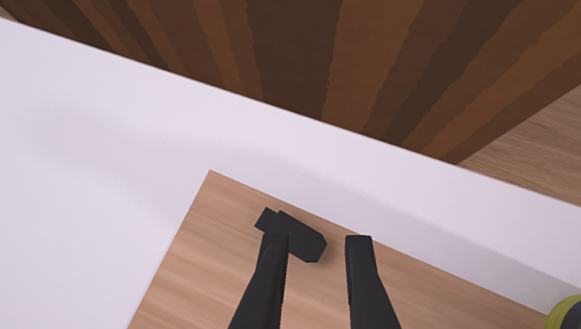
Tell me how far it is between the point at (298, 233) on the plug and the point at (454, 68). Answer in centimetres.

54

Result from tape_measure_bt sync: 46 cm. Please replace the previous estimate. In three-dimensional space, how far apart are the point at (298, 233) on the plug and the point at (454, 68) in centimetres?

46

